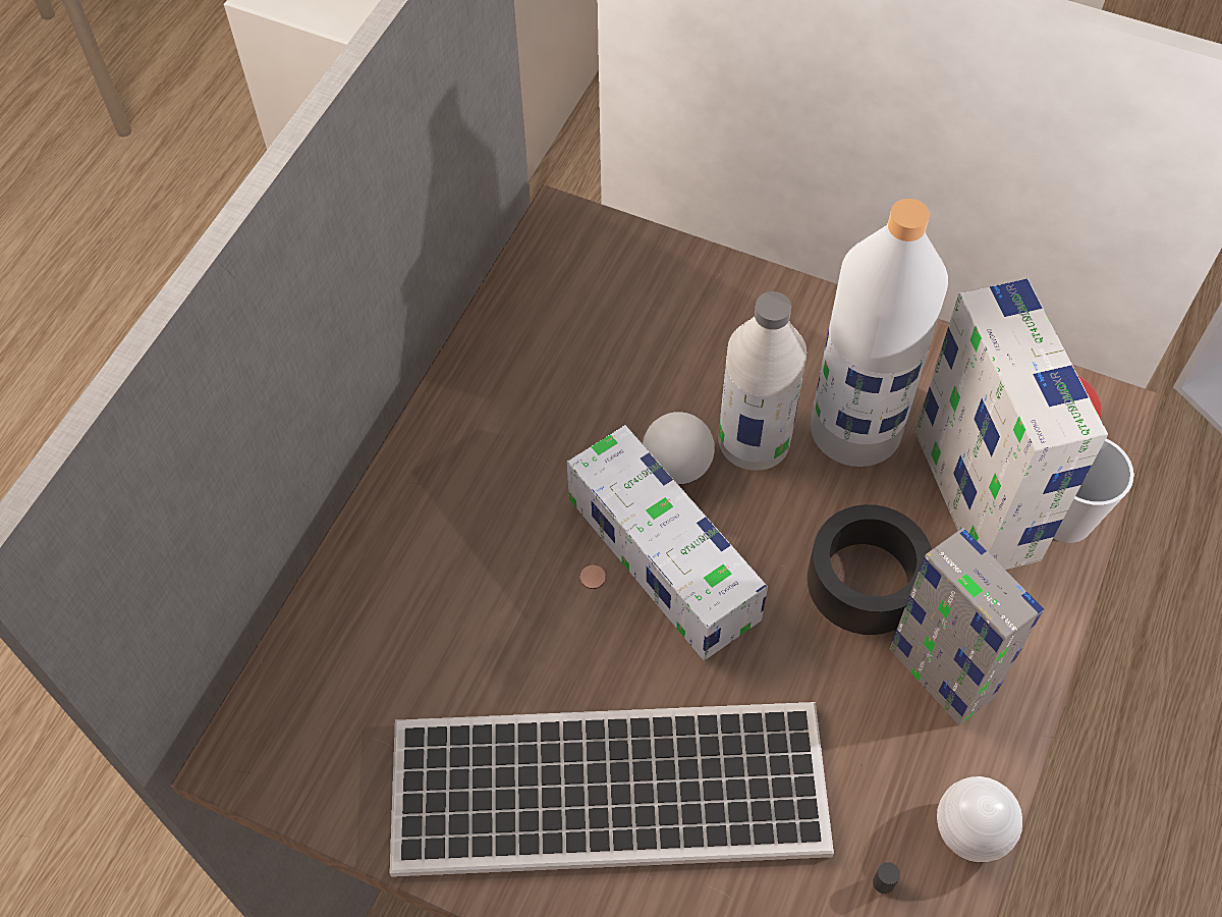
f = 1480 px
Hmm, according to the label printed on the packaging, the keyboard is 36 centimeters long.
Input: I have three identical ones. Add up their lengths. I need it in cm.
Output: 108 centimeters
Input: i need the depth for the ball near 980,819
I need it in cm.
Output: 116.1 centimeters
